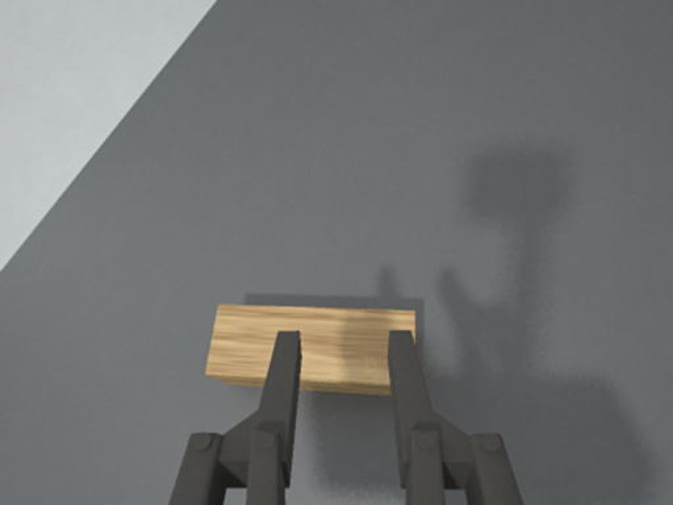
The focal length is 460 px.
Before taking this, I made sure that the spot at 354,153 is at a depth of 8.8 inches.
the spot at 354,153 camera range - 8.8 inches
